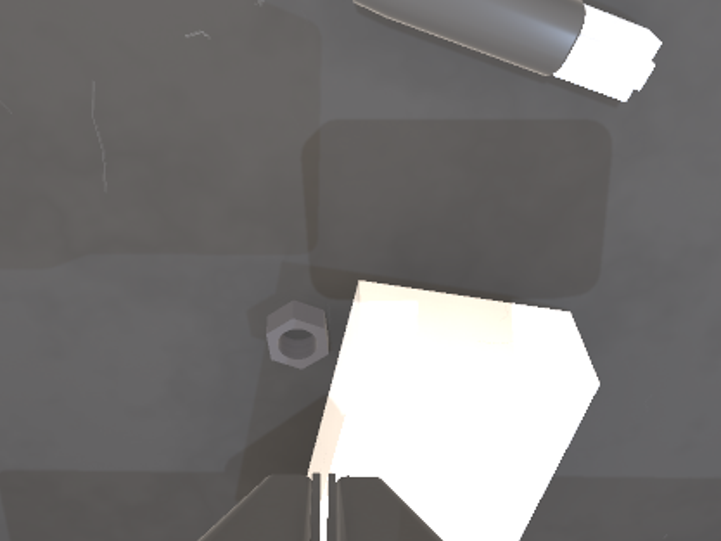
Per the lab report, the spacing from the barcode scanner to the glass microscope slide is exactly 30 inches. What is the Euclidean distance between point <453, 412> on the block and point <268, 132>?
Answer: 2.7 inches
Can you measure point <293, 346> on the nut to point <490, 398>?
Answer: 1.8 inches
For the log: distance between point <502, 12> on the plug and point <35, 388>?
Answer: 5.4 inches
